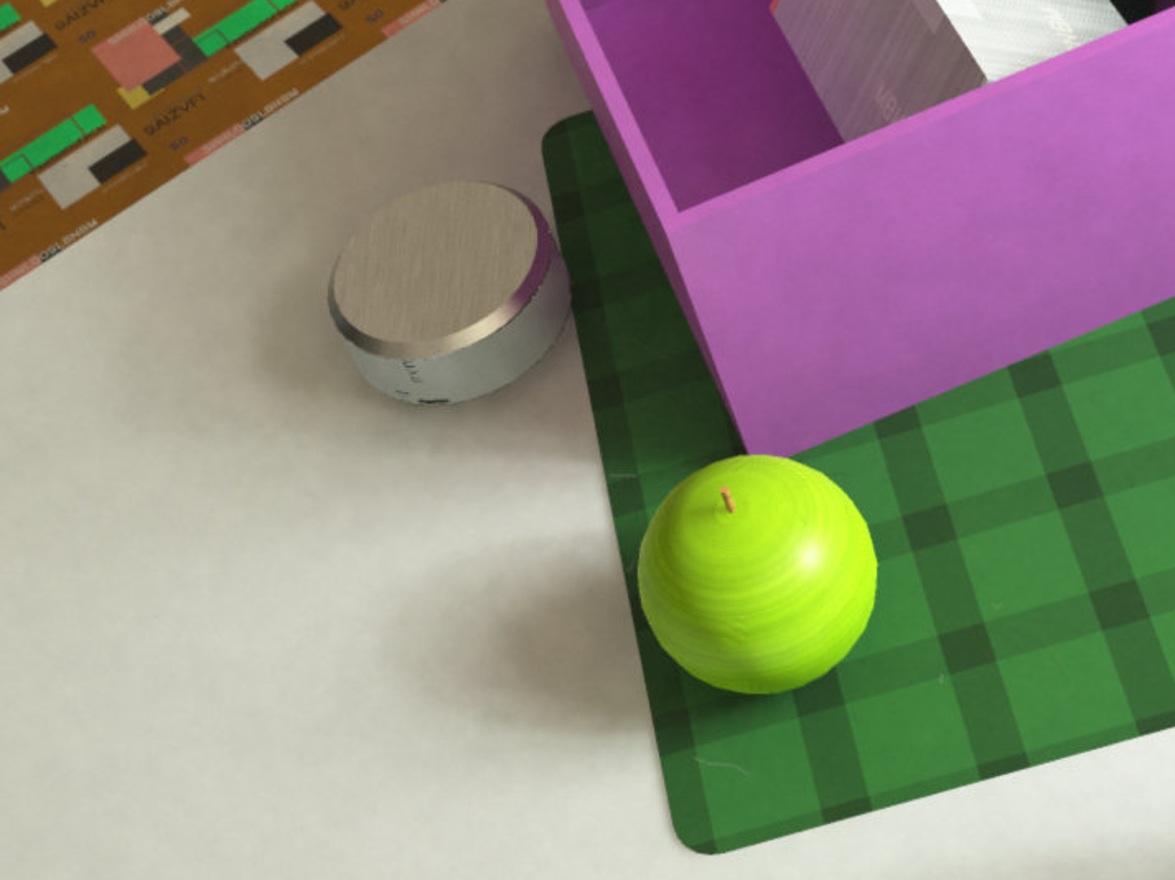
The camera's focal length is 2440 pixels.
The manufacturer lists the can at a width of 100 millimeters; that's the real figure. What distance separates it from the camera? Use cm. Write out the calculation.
Actual size = 10.0 cm (given)
Edges: (347, 345), (554, 241)
Size in the image = √((554 − 347)² + (345 − 241)²) = 232 px
Depth = focal length × actual size / size in the image = 2440 × 10.0 / 232 = 105.2 cm
